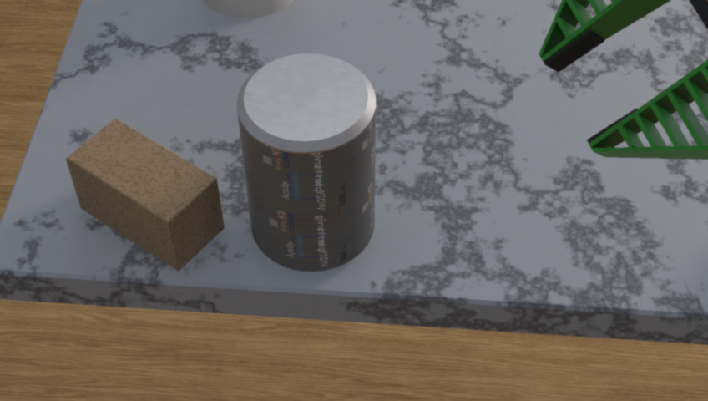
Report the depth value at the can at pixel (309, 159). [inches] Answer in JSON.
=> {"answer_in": 22.7}
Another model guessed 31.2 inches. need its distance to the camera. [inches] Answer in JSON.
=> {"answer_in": 22.7}
